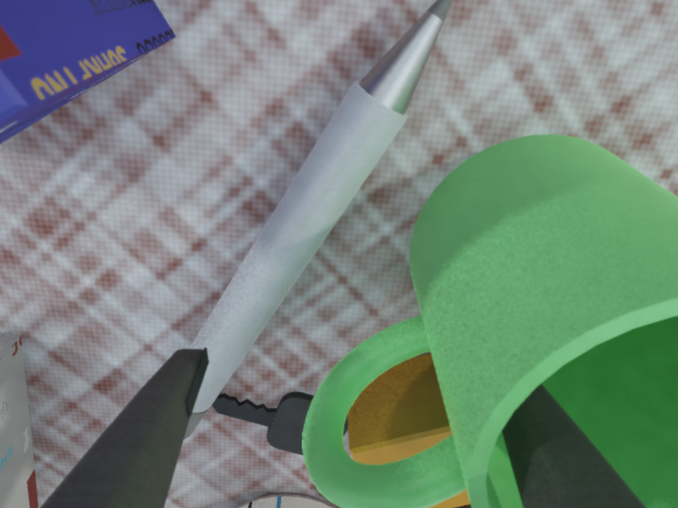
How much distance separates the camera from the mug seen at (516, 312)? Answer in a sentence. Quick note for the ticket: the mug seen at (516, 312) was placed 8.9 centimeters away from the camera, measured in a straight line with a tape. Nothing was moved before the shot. The depth is 8.9 centimeters.
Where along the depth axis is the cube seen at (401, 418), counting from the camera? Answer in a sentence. That's 15.2 centimeters.
